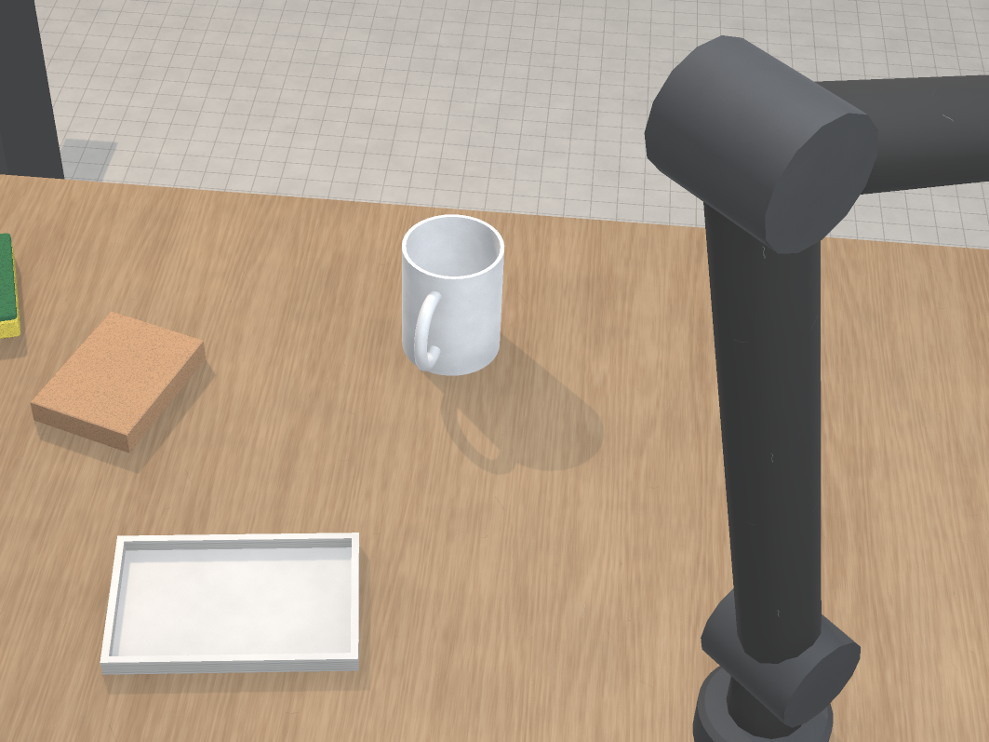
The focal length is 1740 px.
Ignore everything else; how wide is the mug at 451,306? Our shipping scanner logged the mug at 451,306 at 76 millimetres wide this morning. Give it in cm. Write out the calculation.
Real span ≈ 7.6 cm (as stated)
No estimate is needed, so the answer is 7.6 cm.
